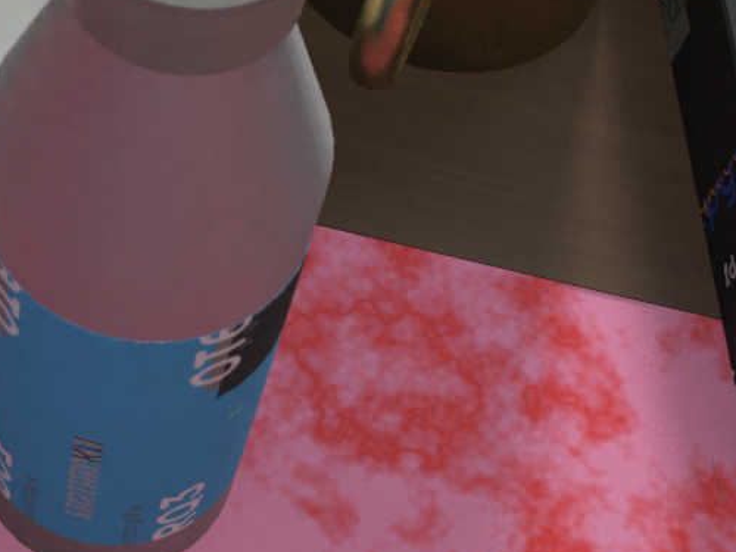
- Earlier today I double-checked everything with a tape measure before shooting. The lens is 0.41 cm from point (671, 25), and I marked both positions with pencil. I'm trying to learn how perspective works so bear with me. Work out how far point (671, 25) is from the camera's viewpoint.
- About 0.413 m, going by the photo. Is 0.41 cm a typo?
